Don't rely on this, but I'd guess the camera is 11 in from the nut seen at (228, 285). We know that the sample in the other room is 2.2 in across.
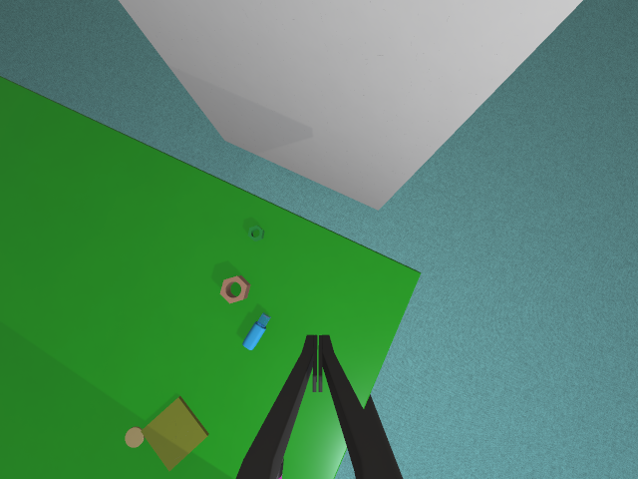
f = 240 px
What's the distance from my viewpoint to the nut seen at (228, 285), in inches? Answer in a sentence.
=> The nut seen at (228, 285) has a depth from the camera of 12.6 in.
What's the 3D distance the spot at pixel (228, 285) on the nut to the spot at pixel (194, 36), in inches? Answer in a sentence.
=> A string stretched from the spot at pixel (228, 285) on the nut to the spot at pixel (194, 36) would measure 27.2 in.
